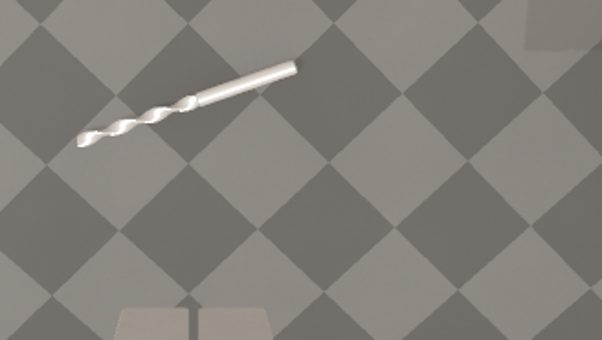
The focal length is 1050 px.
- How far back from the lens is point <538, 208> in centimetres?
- Looks like 25 cm.
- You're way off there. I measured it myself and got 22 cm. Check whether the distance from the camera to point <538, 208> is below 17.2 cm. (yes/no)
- No
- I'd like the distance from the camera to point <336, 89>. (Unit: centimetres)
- 20.7 cm.
